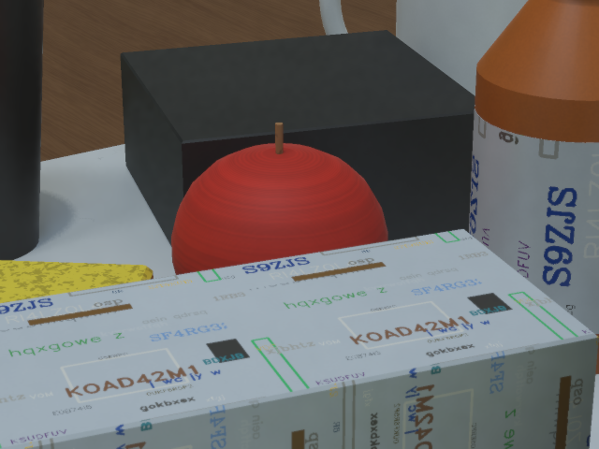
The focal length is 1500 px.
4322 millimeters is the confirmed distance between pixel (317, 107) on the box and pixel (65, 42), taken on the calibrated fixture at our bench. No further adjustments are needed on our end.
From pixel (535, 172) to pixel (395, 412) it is 195 millimeters.
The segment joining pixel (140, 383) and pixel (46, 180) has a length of 438 millimeters.
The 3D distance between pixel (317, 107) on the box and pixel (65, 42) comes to 4322 millimeters.
